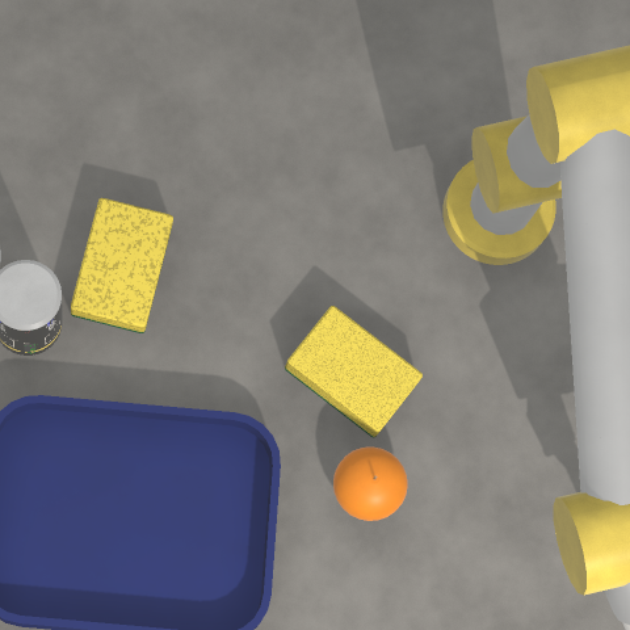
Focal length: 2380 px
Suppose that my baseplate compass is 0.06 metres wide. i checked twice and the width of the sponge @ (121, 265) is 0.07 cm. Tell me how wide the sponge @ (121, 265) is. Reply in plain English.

That 0.07 cm doesn't fit this picture. I'd estimate 0.07 metres.

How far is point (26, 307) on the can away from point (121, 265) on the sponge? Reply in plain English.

roughly 0.14 metres

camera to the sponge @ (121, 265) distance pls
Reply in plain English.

Its depth is about 2.26 metres.

